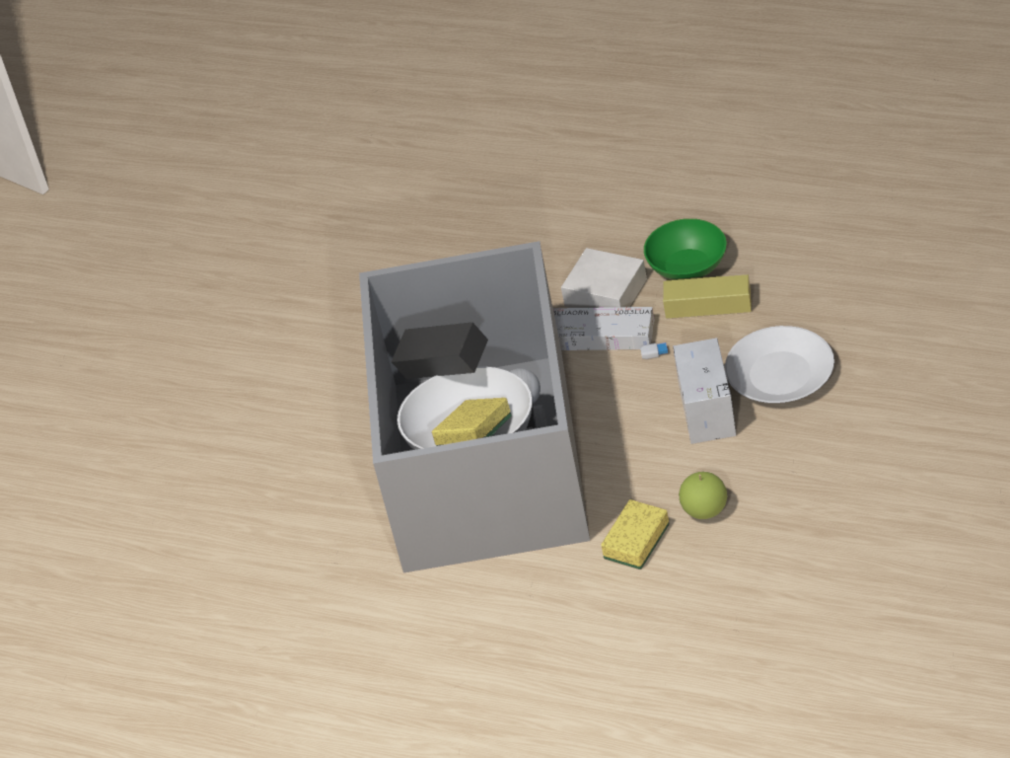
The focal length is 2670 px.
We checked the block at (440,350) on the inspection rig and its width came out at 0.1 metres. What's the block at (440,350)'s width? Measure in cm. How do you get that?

True size = 10.0 cm (as stated)
Answer: 10.0 cm
